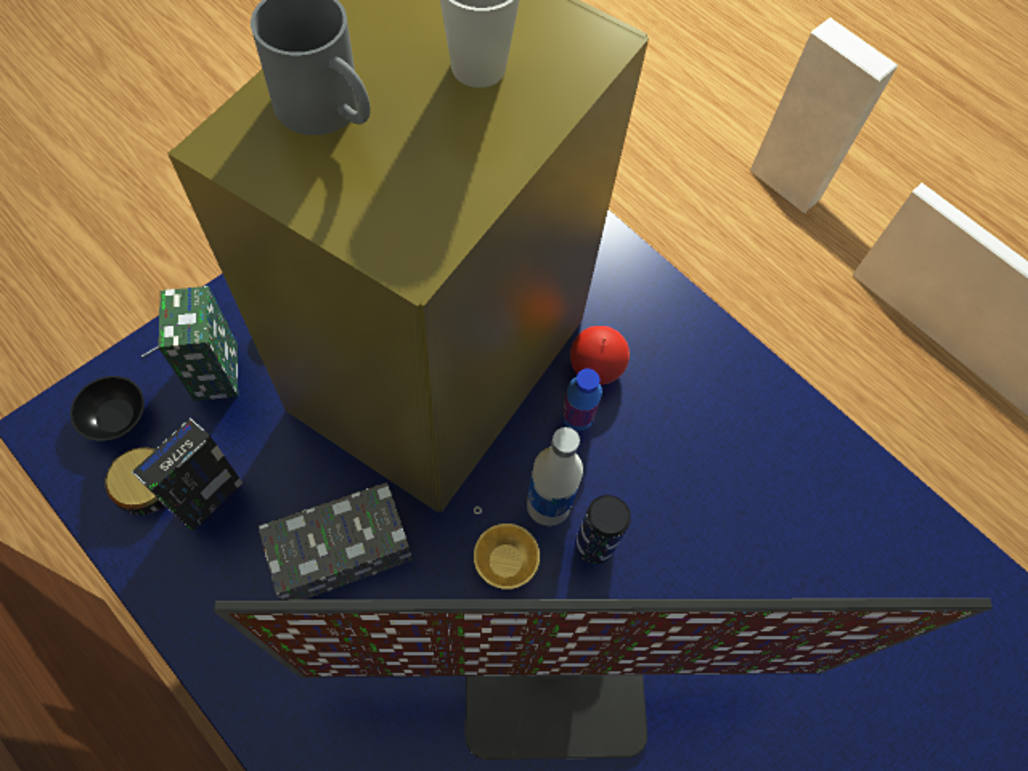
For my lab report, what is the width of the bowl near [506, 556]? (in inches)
About 3.3 in.
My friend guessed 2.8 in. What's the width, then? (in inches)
About 3.3 in.
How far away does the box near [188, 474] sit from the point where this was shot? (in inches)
About 40.9 in.
